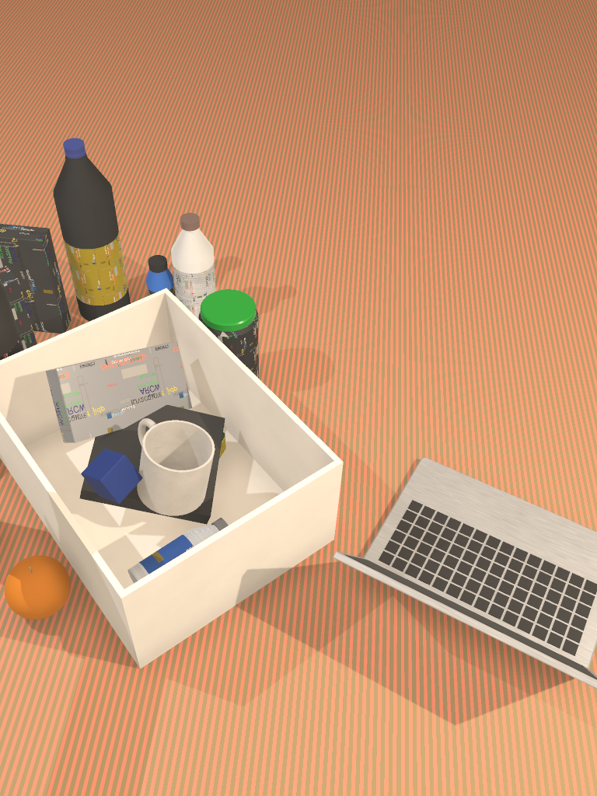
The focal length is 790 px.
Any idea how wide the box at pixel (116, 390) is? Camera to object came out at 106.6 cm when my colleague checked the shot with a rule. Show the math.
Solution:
Depth = 106.6 cm (from the question)
Opposite edges: (111, 356), (127, 426)
Apparent size = √((127 - 111)² + (426 - 356)²) = 72 px
True size = depth · apparent size / focal length = 106.6 · 72 / 790 = 9.7 cm
